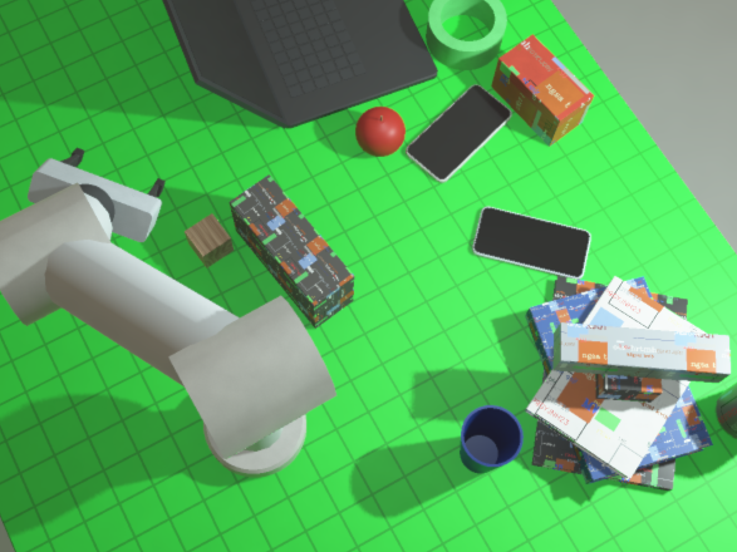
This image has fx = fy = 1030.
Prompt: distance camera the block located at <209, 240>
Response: Approx. 131 centimetres.

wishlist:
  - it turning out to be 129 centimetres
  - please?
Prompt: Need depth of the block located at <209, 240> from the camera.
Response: Approx. 131 centimetres.

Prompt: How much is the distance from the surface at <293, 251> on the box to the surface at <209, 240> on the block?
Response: Approx. 13 centimetres.

